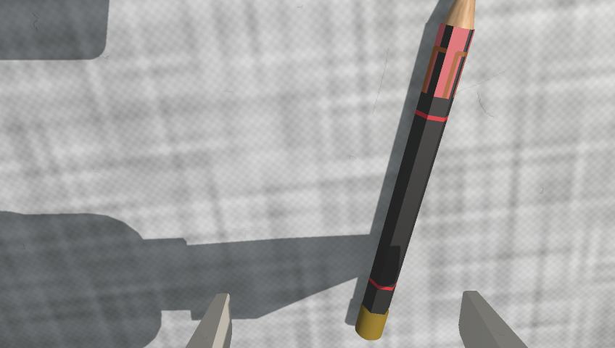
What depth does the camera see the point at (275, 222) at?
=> roughly 15.6 centimetres
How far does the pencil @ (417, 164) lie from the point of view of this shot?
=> roughly 13.8 centimetres
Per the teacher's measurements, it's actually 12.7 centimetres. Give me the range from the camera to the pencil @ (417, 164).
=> 12.7 centimetres
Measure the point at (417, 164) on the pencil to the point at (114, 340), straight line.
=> roughly 11.9 centimetres
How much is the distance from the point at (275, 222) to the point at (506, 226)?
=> roughly 7.3 centimetres
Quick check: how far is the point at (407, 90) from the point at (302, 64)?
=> roughly 3 centimetres
